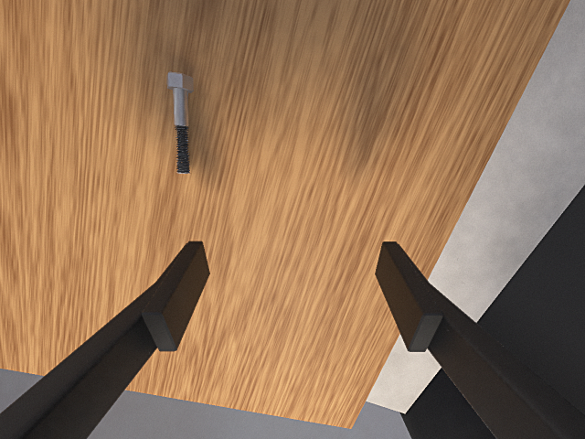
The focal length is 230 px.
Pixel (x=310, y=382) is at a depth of 20.4 centimeters.
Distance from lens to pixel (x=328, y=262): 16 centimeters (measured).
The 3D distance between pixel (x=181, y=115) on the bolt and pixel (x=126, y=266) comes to 10.4 centimeters.
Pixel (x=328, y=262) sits 16 centimeters from the camera.
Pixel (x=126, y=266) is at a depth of 15.4 centimeters.
